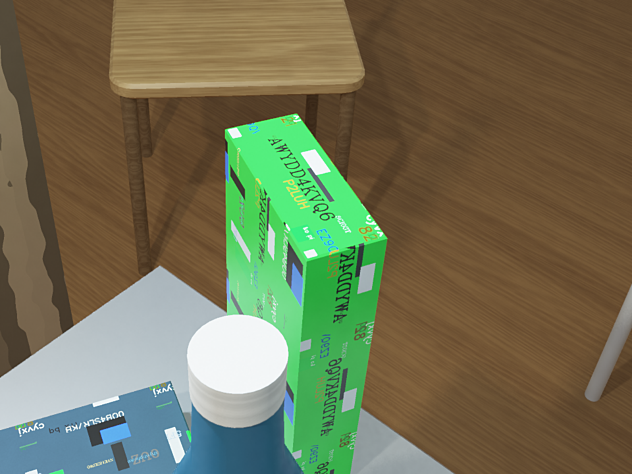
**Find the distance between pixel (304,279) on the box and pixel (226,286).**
Approximately 146.1 centimetres.

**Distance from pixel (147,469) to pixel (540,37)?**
The distance is about 235.4 centimetres.

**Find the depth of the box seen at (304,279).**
The camera is 37.3 centimetres from the box seen at (304,279).

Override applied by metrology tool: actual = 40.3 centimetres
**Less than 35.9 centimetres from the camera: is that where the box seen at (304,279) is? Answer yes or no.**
no

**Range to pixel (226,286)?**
That's 196.7 centimetres.

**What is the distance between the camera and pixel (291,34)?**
It's 178.8 centimetres away.

